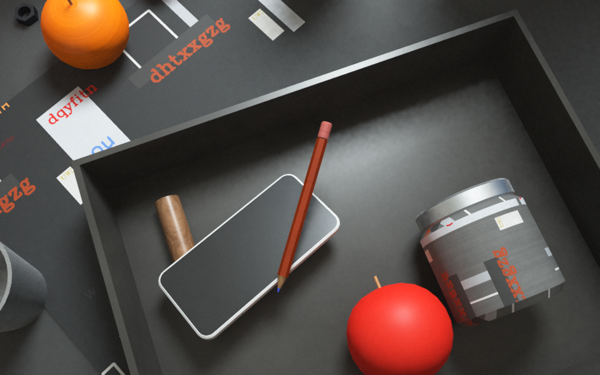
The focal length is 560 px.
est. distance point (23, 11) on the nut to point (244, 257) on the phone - 0.352 m
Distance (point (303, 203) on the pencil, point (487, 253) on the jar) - 0.146 m
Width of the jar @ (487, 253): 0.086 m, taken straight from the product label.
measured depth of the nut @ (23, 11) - 0.576 m
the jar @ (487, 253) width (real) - 0.086 m
